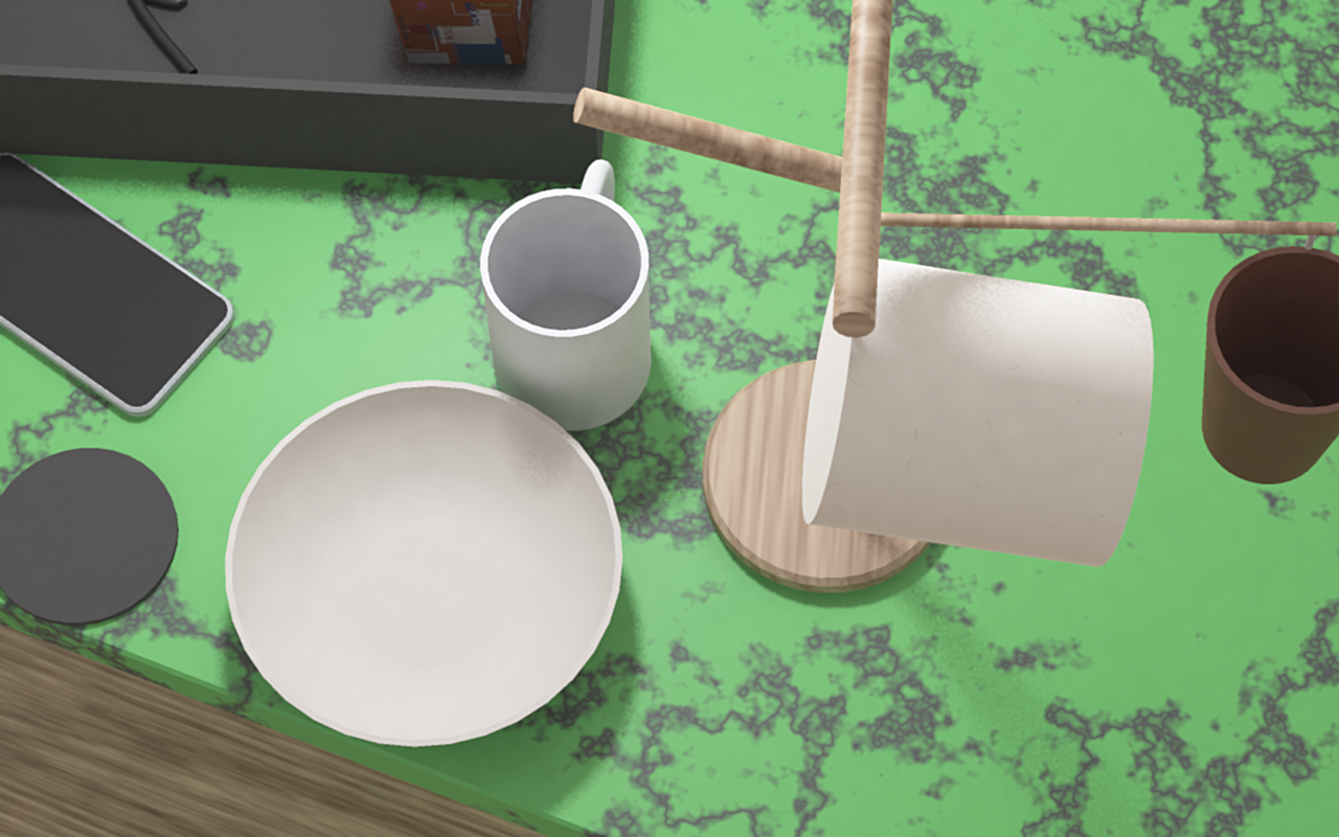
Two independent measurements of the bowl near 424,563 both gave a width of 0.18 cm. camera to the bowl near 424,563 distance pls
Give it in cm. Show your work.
0.18 cm can't be right, so I'll go by the picture.
Actual size ≈ 17.9 cm
Endpoints: (226, 577), (620, 549)
Size in pixels = √((620 − 226)² + (577 − 549)²) = 395 px
Focal length ≈ 3070 px
Distance from the camera = focal length × actual size ÷ size in pixels = 3070 × 17.9 ÷ 395 = 139.1 cm
